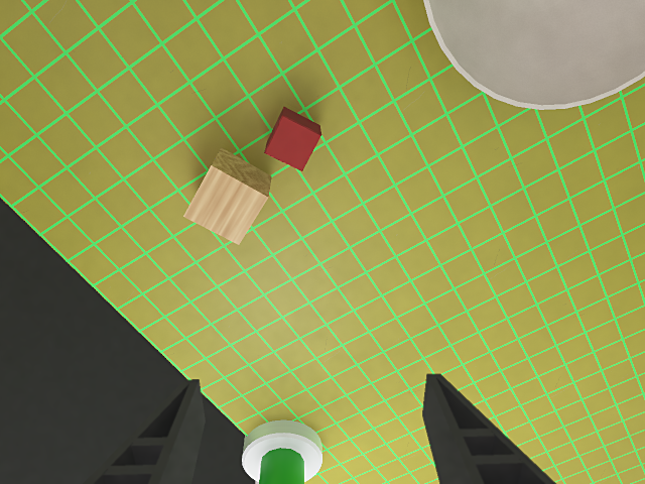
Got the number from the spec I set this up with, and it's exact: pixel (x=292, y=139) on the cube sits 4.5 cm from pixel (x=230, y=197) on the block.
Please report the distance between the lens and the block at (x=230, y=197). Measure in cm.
about 24.4 centimeters
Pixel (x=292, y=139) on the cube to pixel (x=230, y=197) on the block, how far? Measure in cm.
4.5 centimeters
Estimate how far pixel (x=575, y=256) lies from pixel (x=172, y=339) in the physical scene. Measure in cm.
about 28.5 centimeters
